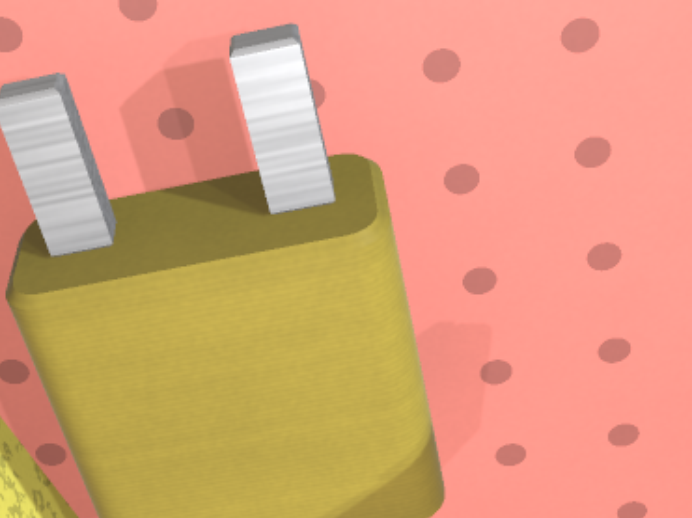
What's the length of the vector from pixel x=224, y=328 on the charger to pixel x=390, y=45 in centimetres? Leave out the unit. 3.2
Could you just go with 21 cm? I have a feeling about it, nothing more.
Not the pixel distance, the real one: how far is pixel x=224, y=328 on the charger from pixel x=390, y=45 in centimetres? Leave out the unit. 3.2
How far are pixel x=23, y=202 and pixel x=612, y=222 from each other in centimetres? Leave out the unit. 6.2
